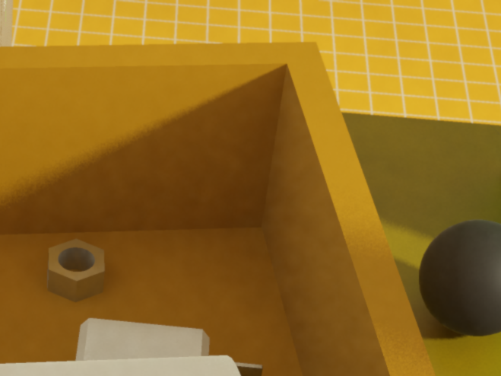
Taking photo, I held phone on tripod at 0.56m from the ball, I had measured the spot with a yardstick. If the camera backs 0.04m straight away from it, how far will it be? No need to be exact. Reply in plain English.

That comes to 0.6m.

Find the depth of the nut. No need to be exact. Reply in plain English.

The nut sits 0.59m from the camera.

